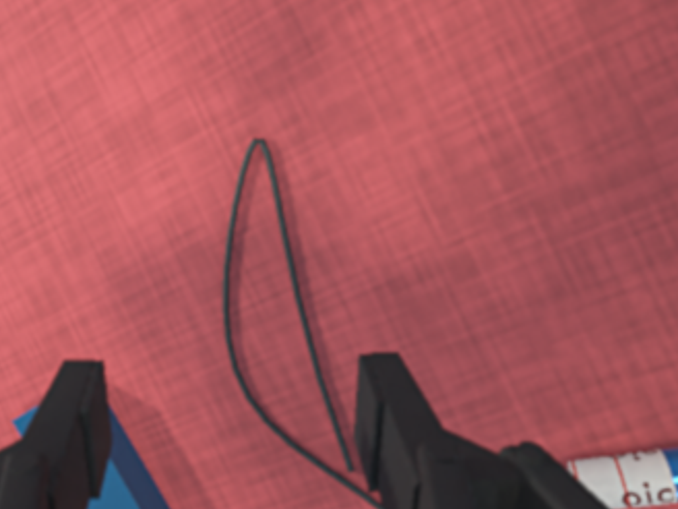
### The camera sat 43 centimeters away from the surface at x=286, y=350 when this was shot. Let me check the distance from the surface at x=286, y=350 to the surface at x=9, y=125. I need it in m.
~0.245 meters.

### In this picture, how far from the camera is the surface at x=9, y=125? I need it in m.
~0.441 meters.

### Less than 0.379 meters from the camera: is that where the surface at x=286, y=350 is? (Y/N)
N.

